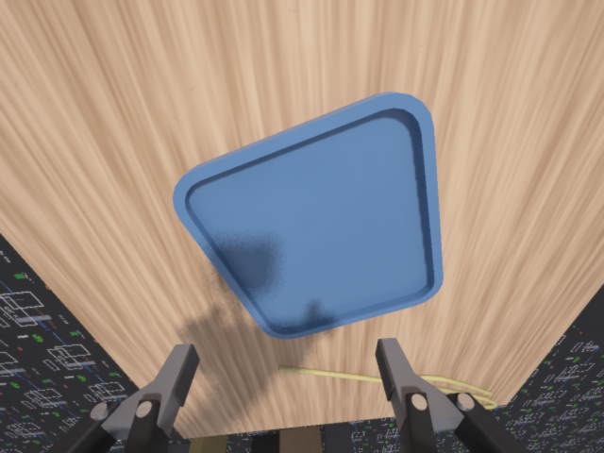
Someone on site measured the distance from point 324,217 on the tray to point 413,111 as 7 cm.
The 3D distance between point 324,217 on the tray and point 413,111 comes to 7 cm.
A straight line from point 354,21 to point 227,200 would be 10 cm long.
